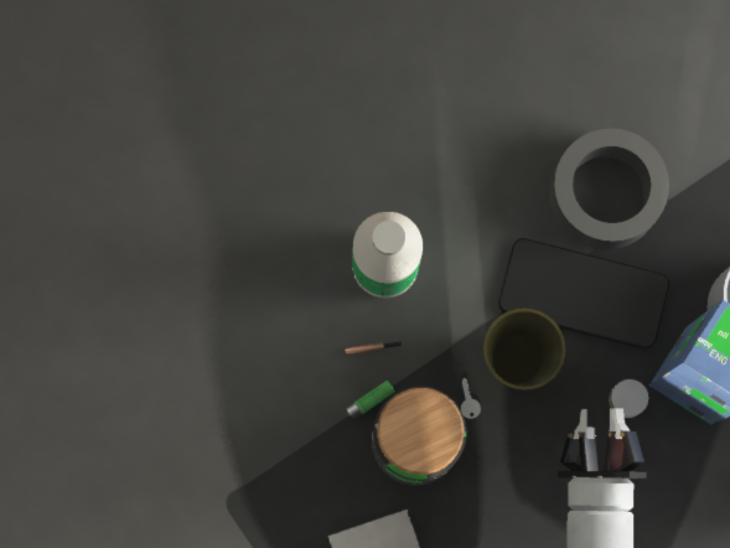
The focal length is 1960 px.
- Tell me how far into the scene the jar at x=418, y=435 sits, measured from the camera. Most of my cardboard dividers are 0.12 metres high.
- 1.8 metres
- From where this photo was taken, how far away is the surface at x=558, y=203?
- 1.9 metres
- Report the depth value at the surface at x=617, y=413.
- 1.8 metres
